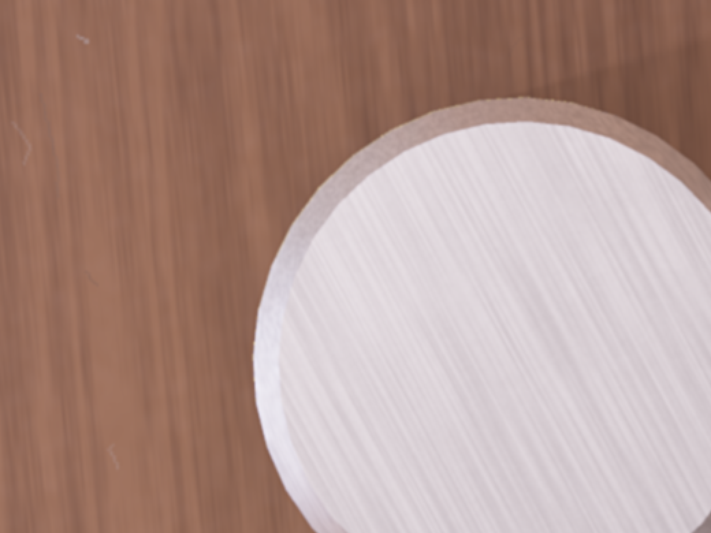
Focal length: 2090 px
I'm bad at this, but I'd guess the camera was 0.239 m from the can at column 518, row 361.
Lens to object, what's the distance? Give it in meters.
~0.331 m.
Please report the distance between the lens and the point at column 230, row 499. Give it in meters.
~0.366 m.
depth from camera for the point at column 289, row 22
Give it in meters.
~0.364 m.
